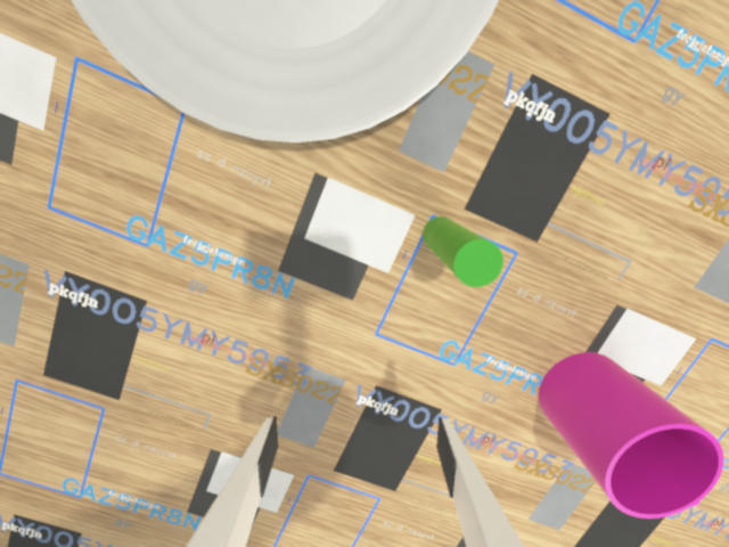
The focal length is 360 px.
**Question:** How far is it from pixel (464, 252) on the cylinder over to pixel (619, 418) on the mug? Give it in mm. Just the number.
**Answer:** 157

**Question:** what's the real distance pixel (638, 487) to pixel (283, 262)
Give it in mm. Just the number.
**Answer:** 289

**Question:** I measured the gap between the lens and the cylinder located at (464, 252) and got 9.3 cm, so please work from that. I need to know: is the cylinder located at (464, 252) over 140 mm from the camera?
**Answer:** nope

